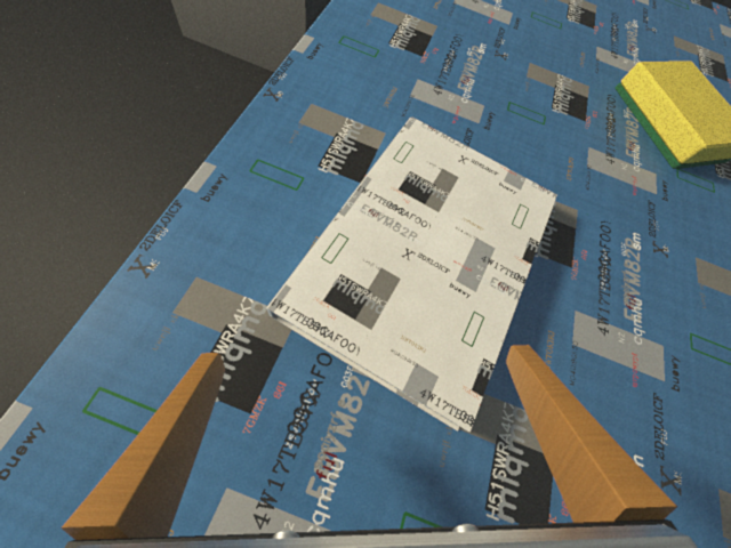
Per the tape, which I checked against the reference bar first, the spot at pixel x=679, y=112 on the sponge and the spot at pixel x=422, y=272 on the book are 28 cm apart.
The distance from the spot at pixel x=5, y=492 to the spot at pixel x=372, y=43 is 37 cm.
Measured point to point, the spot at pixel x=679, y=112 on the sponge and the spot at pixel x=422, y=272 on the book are 28 cm apart.
